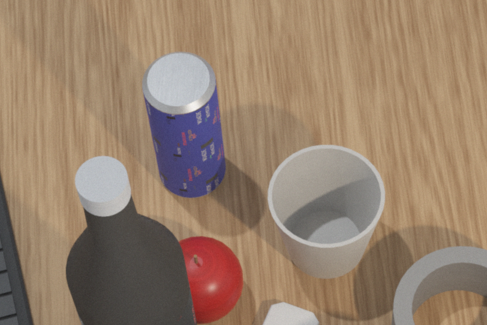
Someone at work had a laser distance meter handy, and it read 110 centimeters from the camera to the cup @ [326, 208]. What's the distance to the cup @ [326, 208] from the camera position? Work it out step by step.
Distance ≈ 110.0 cm (as stated)
Answer: 110.0 cm
